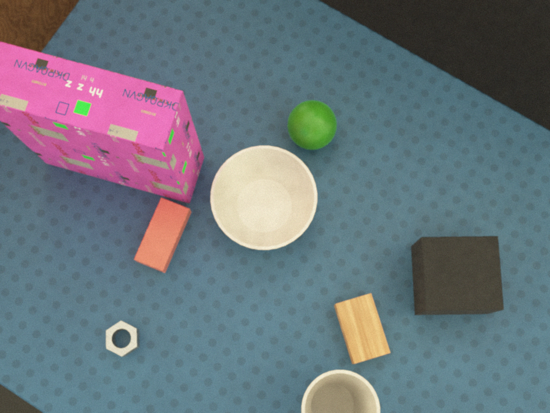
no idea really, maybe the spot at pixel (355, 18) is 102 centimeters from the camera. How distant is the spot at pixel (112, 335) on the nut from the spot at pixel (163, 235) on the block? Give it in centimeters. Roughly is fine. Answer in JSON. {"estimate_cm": 12}
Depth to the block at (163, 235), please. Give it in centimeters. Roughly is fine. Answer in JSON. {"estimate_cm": 80}
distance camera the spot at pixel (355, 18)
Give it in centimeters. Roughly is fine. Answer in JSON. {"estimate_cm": 128}
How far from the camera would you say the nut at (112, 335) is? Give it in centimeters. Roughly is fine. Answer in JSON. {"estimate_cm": 78}
